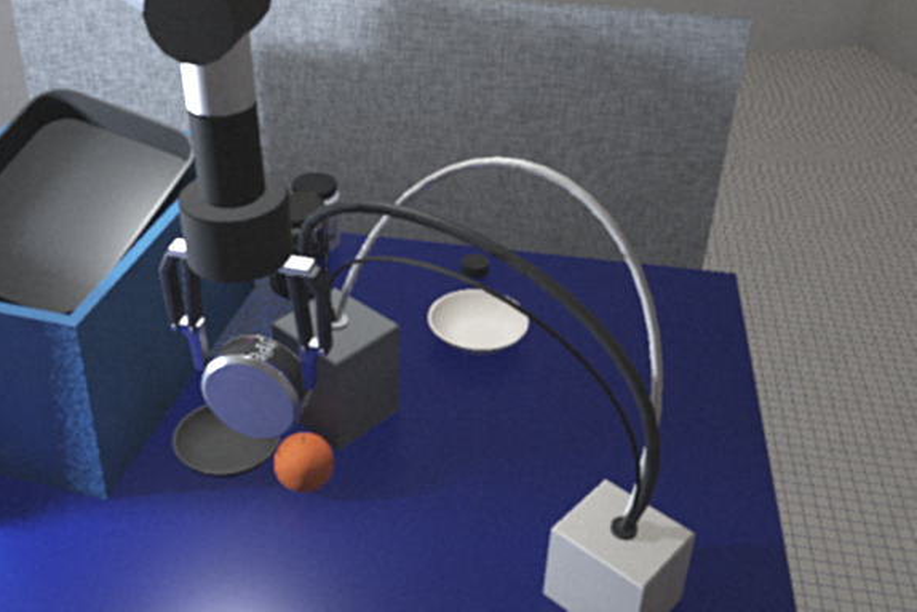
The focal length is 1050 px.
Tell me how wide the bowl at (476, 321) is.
About 0.114 m across.
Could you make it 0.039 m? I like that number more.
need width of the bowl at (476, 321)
Probably around 0.114 m.
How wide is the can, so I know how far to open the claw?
Around 0.081 m, I'd say.
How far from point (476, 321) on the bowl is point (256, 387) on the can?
0.552 m or so.
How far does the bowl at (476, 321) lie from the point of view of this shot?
1.342 m or so.
